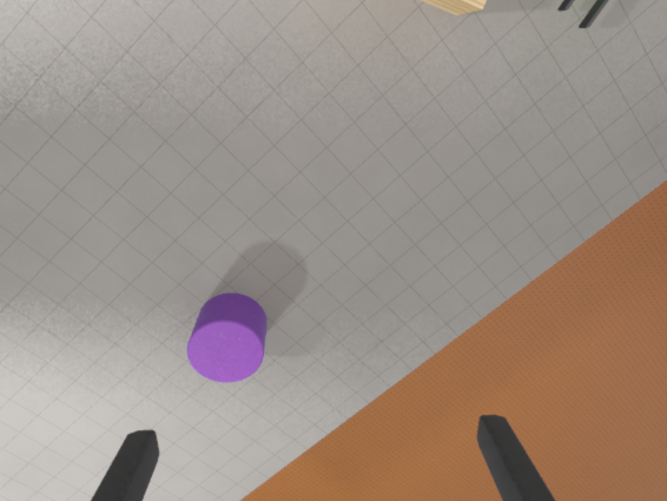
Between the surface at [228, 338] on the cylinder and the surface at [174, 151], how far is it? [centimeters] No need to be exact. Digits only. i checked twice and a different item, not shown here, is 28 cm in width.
9

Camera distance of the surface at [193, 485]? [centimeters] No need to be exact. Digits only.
30

